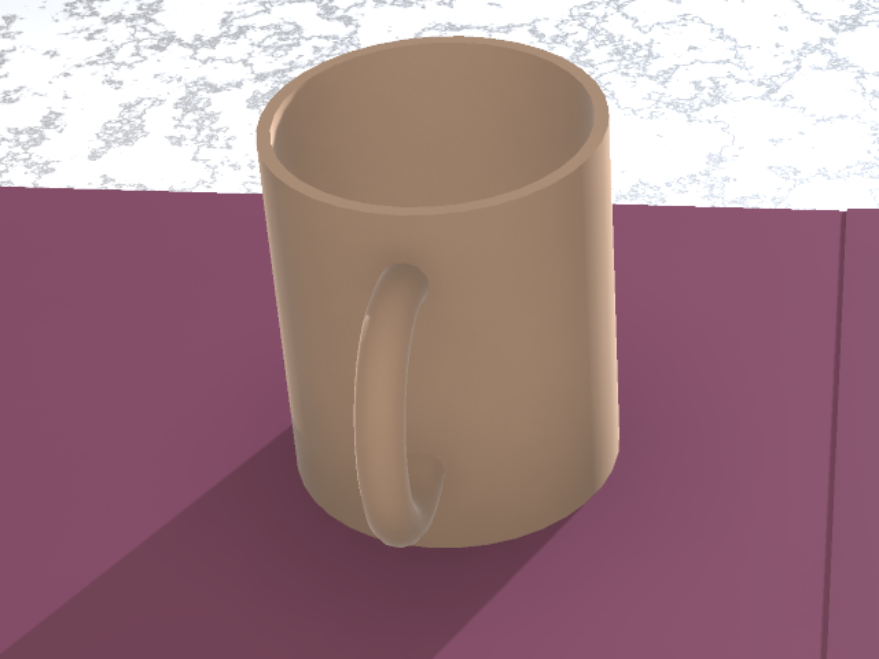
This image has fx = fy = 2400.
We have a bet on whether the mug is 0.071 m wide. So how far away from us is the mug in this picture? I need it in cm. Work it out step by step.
Physical span ≈ 7.2 cm
Opposite edges: (277, 298), (614, 285)
Span in the image = √((614 - 277)² + (298 - 285)²) = 337 px
Distance from the camera = focal length × physical span / span in the image = 2400 × 7.2 / 337 = 51.3 cm
